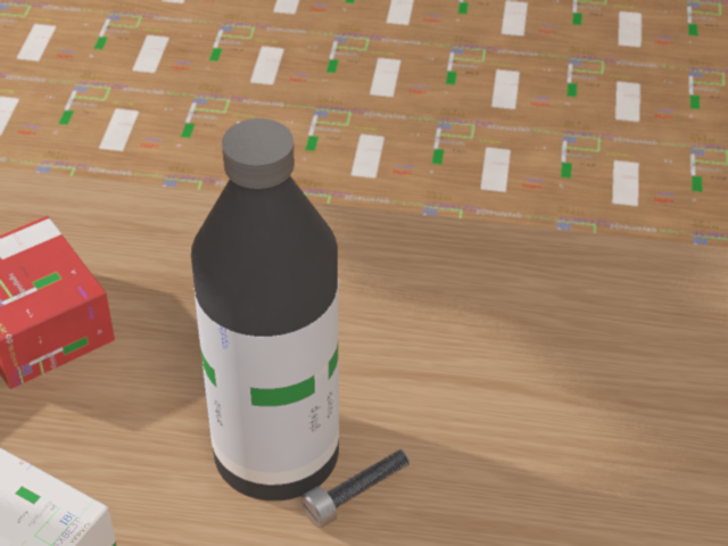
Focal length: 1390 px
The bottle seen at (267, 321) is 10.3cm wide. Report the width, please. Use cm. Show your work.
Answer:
Real size = 10.3 cm (given)
No estimate is needed, so the answer is 10.3 cm.
